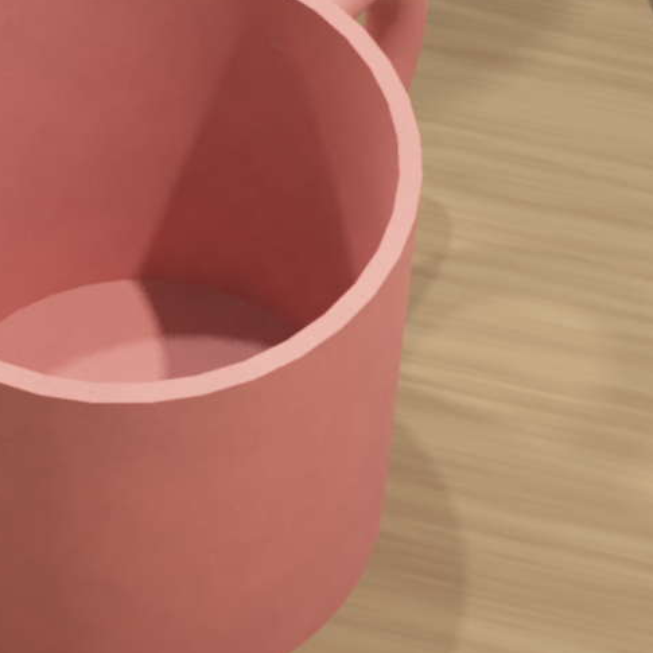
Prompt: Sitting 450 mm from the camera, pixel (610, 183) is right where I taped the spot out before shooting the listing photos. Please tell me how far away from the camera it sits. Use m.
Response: 0.45

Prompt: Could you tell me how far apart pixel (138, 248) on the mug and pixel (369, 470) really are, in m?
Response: 0.069

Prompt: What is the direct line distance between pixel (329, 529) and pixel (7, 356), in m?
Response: 0.076

